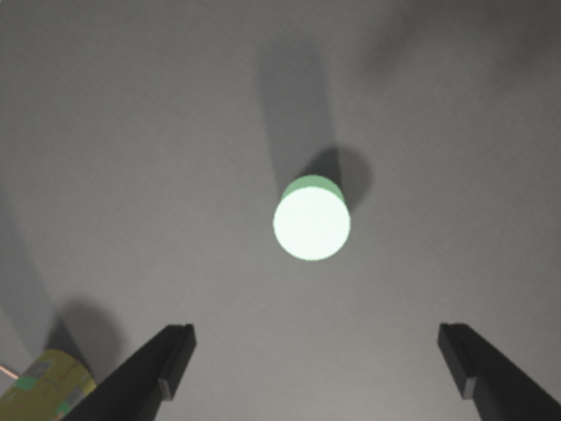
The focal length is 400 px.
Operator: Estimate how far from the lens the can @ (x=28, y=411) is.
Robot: 23 cm.
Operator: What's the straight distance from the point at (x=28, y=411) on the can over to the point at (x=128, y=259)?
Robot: 14 cm.
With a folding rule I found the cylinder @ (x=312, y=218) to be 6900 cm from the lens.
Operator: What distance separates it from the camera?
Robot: I think there's been a mix-up: it looks like 22 cm, not 6900 cm.
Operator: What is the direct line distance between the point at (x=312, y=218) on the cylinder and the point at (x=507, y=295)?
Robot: 17 cm.
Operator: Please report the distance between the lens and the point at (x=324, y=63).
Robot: 23 cm.
